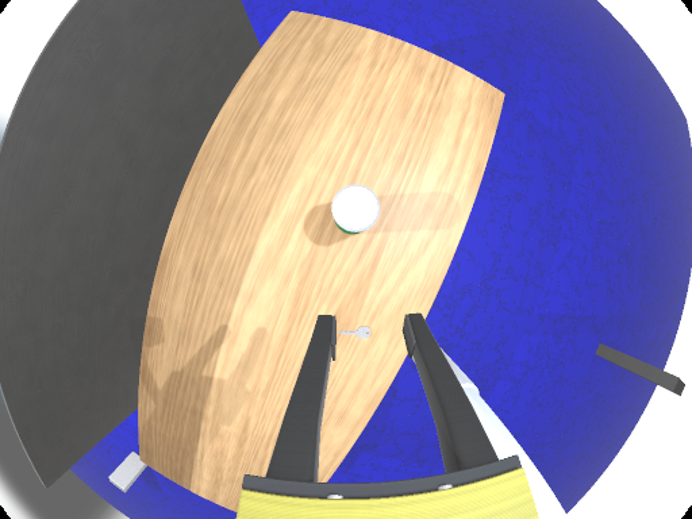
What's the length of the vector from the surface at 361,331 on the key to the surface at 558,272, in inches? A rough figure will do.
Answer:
57
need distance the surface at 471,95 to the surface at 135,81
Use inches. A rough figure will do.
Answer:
28
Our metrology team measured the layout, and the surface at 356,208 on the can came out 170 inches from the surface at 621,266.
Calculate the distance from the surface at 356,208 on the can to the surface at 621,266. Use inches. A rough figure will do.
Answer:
170
